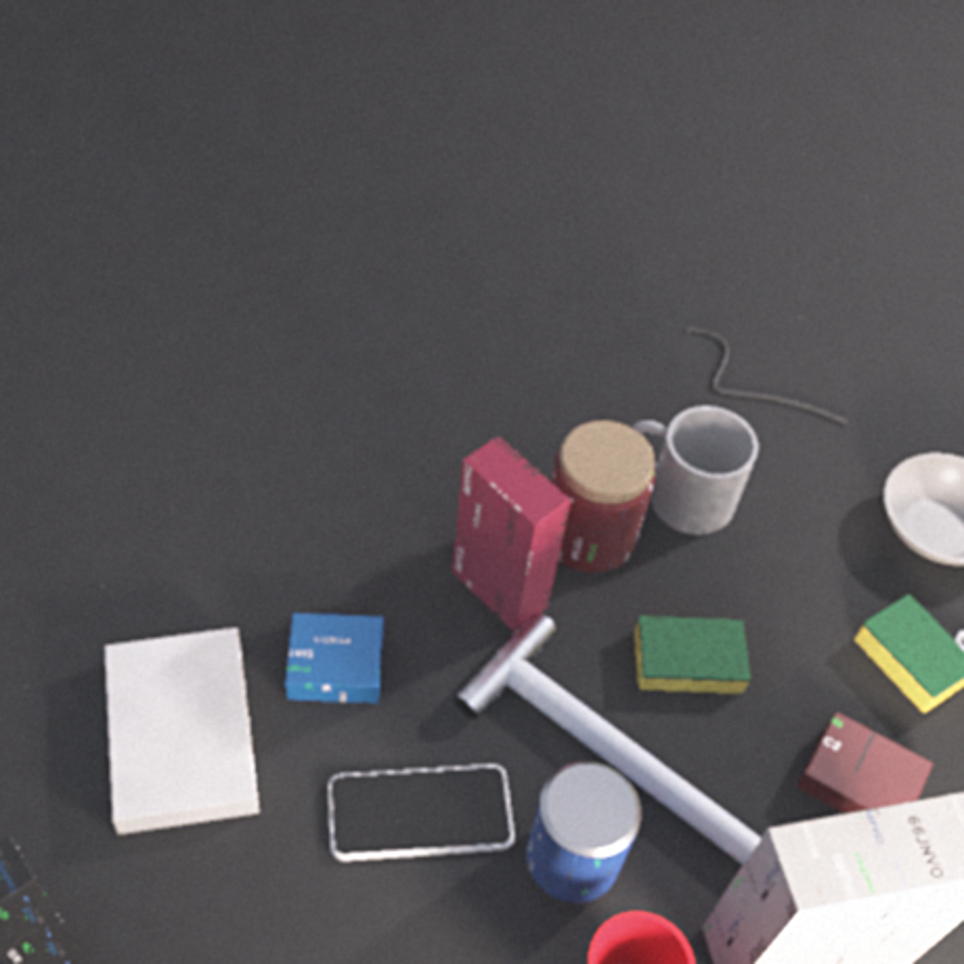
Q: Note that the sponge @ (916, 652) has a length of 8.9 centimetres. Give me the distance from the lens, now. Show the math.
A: Actual span ~ 8.9 cm (given)
Endpoints: (878, 612), (952, 690)
Span in pixels = sqrt((952 - 878)**2 + (690 - 612)**2) = 108 px
Focal length ~ 1320 px
Depth = focal length * actual span / span in pixels = 1320 * 8.9 / 108 = 108.8 cm
